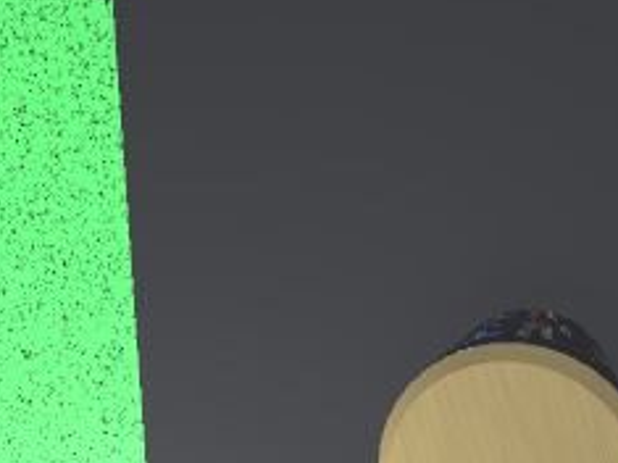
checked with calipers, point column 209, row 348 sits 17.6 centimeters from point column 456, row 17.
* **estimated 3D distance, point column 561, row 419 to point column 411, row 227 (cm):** 12.2
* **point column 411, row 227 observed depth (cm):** 20.7
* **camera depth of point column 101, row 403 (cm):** 28.1
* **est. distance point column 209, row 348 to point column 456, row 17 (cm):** 17.6
